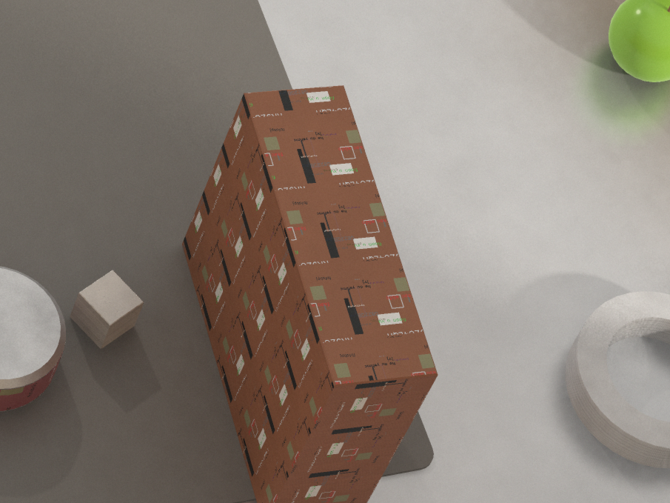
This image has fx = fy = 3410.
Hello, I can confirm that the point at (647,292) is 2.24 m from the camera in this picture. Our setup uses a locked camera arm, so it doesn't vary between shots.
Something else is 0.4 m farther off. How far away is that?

2.64 m.

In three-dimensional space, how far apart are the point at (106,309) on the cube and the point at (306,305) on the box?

0.18 m.

